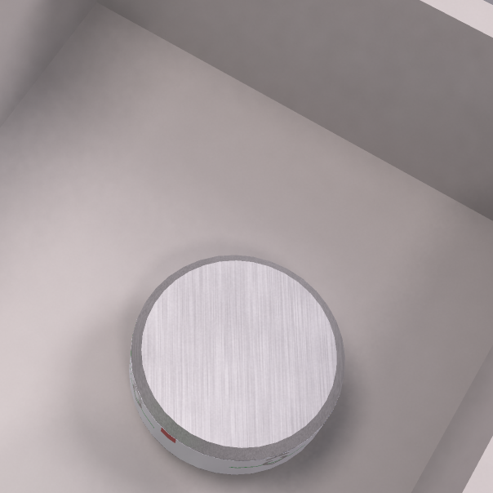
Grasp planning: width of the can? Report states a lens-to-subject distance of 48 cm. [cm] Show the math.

Distance ≈ 48.0 cm (as stated)
Edges: (131, 354), (344, 375)
Apparent span = √((344 - 131)² + (375 - 354)²) = 214 px
Focal length ≈ 1210 px
Physical span = distance · apparent span / focal length = 48.0 · 214 / 1210 = 8.5 cm
